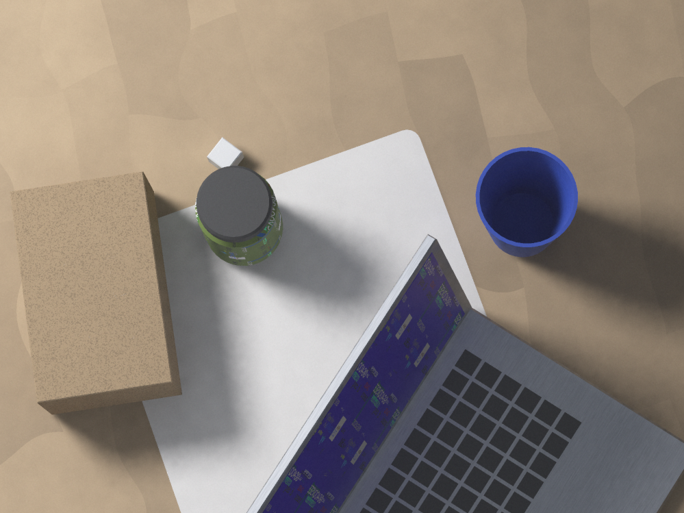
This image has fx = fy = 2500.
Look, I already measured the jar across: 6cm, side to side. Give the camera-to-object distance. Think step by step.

True size ≈ 6.0 cm, as given
Endpoints: (200, 228), (276, 203)
Apparent size = sqrt((276 - 200)^2 + (228 - 203)^2) = 80 px
Depth = focal length * true size / apparent size = 2500 * 6.0 / 80 = 187.5 cm
